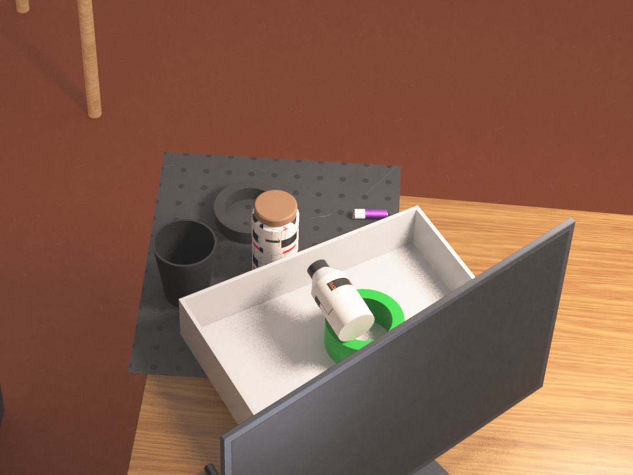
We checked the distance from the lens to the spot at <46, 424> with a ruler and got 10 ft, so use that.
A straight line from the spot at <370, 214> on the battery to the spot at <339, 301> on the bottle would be 0.9 ft long.
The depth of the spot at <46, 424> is 10 ft.
